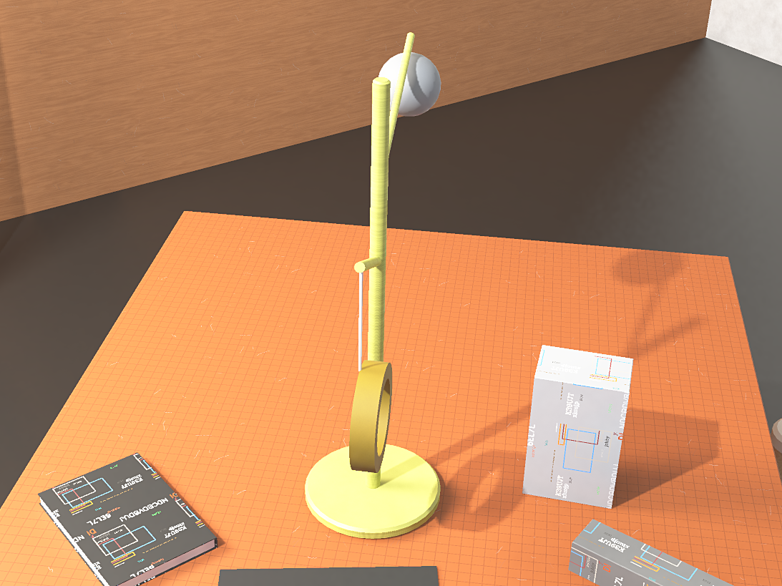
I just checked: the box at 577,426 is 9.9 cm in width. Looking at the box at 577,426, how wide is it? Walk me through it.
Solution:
True size: about 9.9 cm, as given
Answer: 9.9 cm
